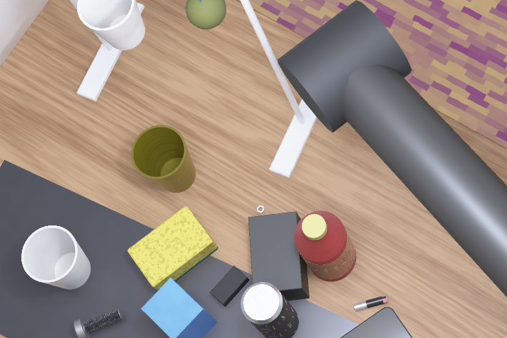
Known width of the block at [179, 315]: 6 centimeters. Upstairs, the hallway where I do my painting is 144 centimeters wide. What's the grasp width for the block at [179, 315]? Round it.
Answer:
The width across the block at [179, 315] works out to 6 centimeters.
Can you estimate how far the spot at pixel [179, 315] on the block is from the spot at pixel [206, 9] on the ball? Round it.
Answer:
Measured in 3D, the distance from the spot at pixel [206, 9] on the ball to the spot at pixel [179, 315] on the block is 45 centimeters.
